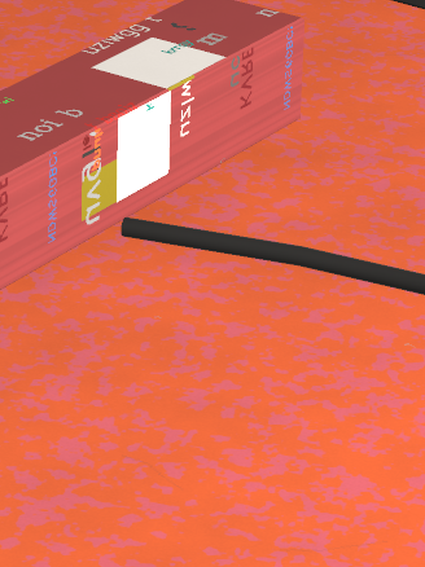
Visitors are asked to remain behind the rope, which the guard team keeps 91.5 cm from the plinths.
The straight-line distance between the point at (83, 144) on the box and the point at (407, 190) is 12.4 cm.
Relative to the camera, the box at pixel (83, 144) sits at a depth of 99.8 cm.
